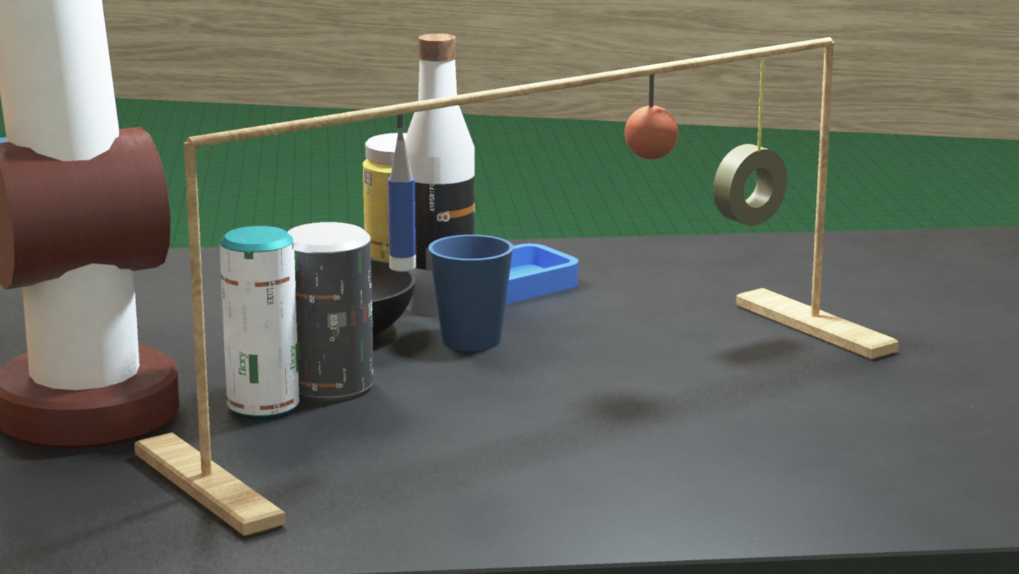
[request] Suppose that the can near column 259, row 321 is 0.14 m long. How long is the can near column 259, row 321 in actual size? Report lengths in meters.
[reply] 0.14 m
